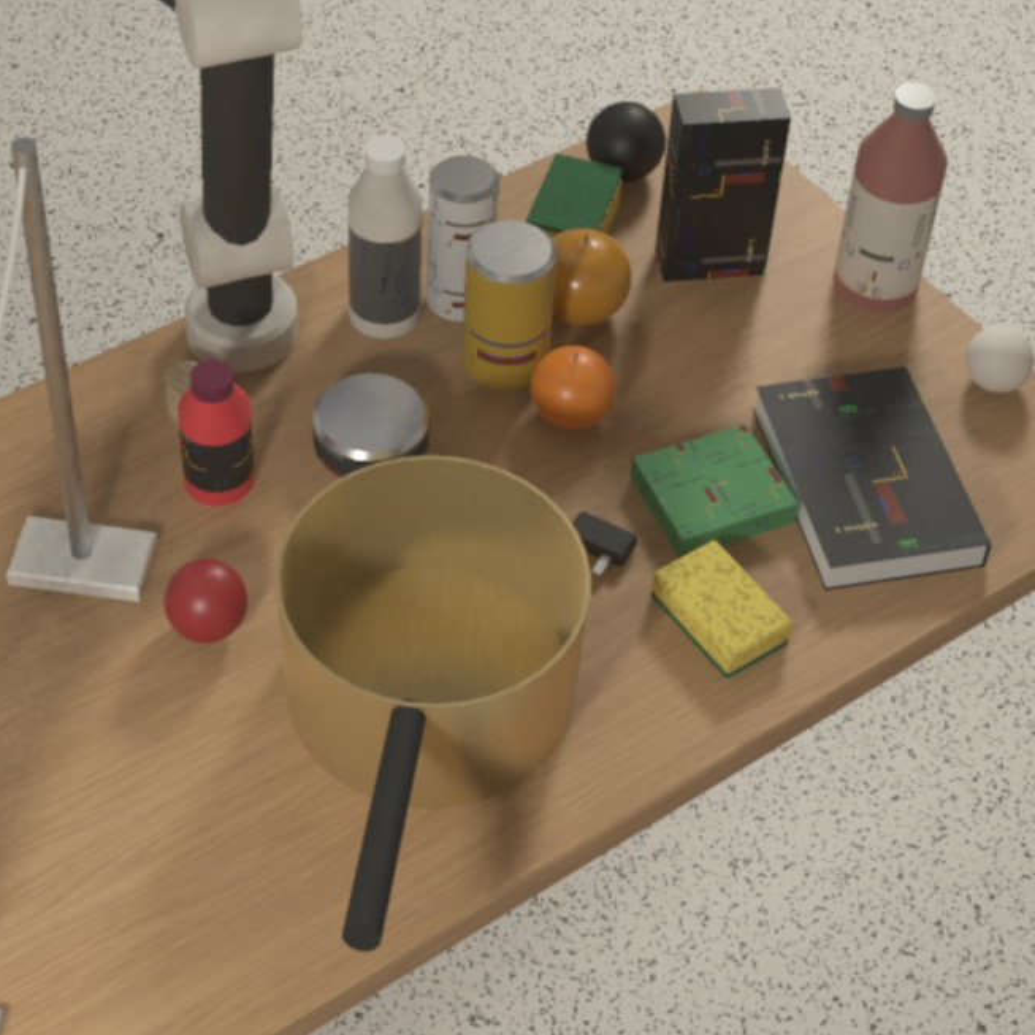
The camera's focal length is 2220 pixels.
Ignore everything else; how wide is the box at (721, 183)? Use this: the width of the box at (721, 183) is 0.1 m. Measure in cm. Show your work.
Physical size ≈ 10.0 cm (from the question)
There's nothing to calculate: the width is 10.0 cm.
